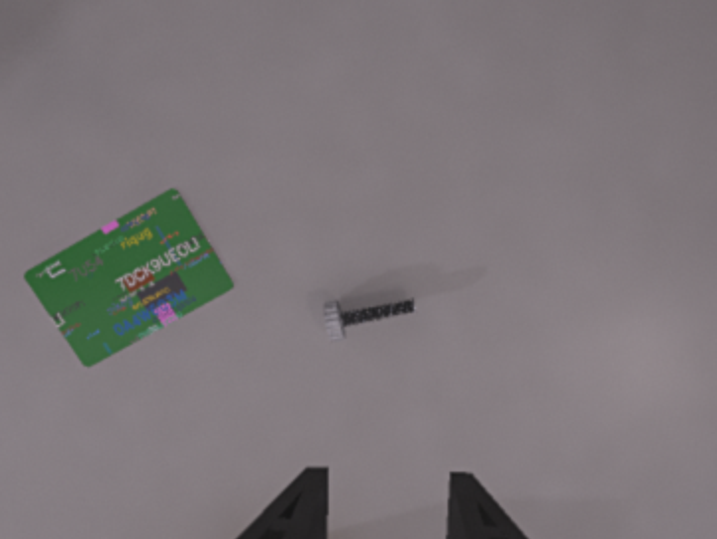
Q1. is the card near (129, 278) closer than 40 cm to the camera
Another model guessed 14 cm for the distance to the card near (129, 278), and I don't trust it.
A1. yep

